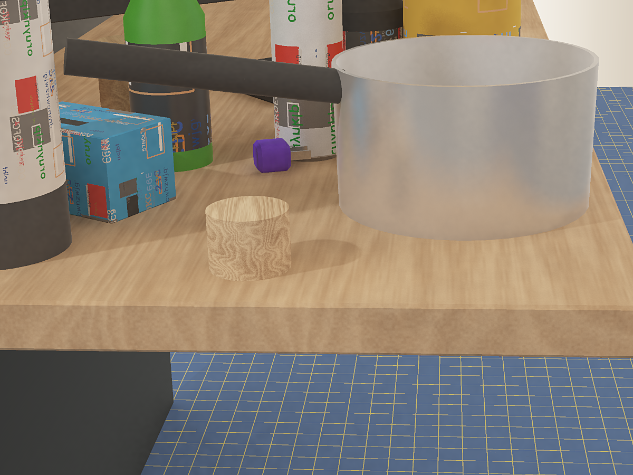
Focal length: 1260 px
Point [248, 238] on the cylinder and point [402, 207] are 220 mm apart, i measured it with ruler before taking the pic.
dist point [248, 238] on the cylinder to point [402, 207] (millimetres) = 220
